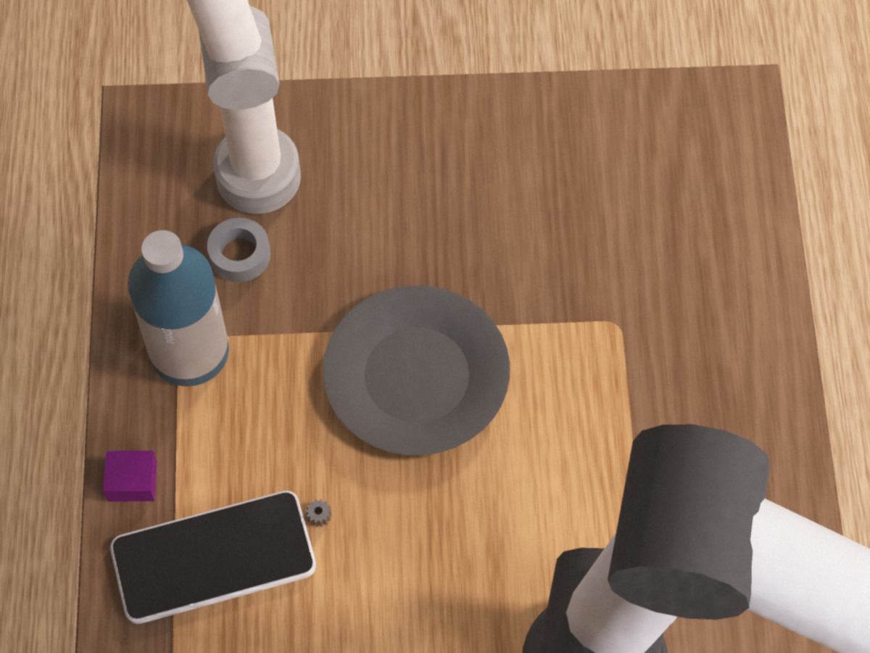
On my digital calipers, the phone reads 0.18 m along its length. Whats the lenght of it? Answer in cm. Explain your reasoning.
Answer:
Real size ≈ 18.0 cm (as stated)
No estimate is needed, so the answer is 18.0 cm.
